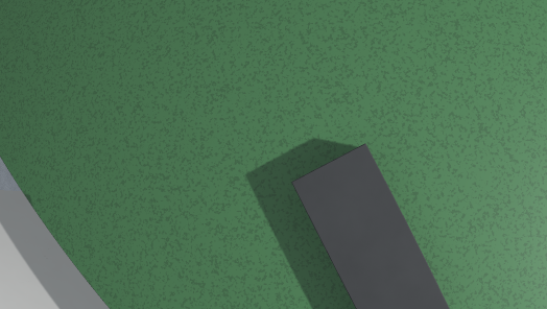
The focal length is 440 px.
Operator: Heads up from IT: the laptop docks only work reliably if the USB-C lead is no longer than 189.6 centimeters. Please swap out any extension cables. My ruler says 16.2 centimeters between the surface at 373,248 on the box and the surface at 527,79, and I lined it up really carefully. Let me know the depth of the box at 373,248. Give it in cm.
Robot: 25.2 centimeters
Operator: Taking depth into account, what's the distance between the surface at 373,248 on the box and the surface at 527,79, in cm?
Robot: 16.2 centimeters
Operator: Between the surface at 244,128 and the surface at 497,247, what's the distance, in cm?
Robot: 19.2 centimeters
